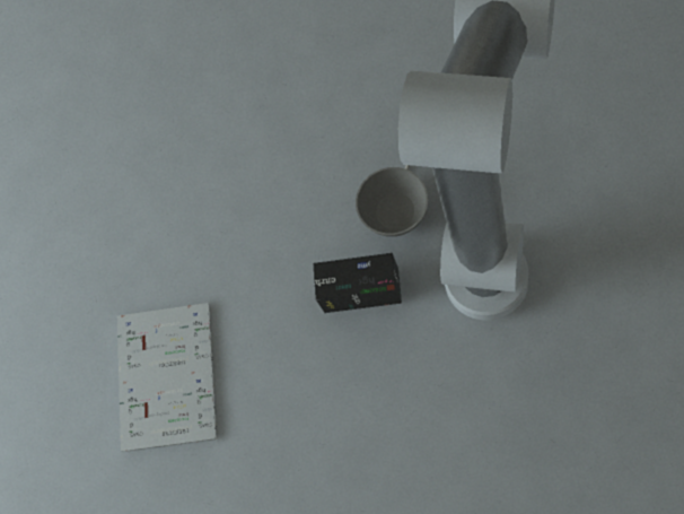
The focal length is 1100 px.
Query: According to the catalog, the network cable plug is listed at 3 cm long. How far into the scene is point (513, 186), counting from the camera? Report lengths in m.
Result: The distance from the camera to point (513, 186) is 1.81 metres.
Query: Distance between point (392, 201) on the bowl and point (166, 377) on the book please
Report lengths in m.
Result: Taking depth into account, point (392, 201) on the bowl and point (166, 377) on the book are 0.47 metres apart.
